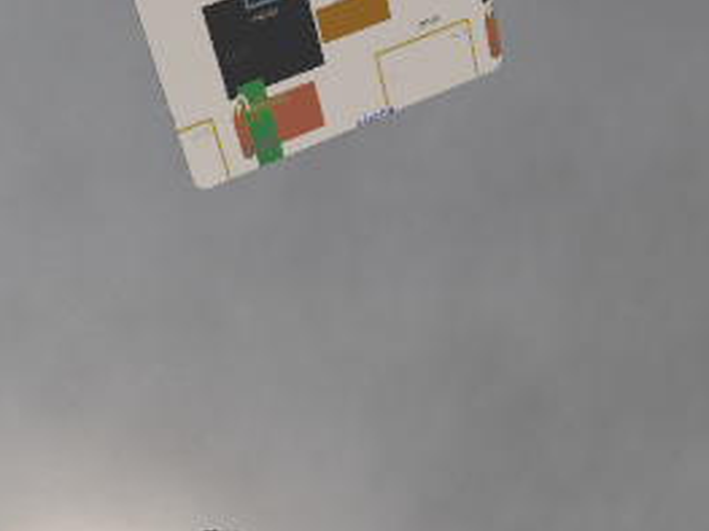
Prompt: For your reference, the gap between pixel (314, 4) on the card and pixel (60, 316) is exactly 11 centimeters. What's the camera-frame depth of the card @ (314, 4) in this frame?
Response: 22 centimeters

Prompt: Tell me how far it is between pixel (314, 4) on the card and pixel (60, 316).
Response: 11 centimeters

